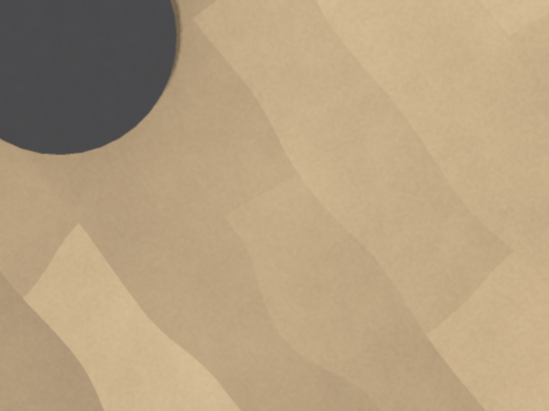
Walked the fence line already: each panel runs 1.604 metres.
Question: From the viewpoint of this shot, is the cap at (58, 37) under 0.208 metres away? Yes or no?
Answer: No

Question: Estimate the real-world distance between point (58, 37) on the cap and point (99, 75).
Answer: Roughly 0.009 metres

